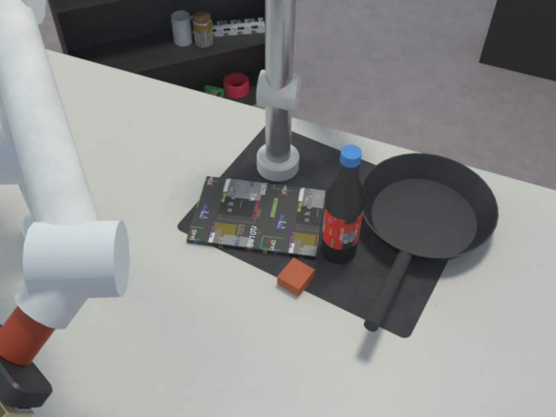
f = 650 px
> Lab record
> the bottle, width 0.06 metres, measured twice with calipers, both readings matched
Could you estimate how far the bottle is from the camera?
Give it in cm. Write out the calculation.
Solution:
Actual span ≈ 6.0 cm (given)
Endpoints: (325, 201), (363, 207)
Span in pixels = sqrt((363 - 325)^2 + (207 - 201)^2) = 38 px
Distance from the camera = focal length * actual span / span in pixels = 650 * 6.0 / 38 = 102.6 cm
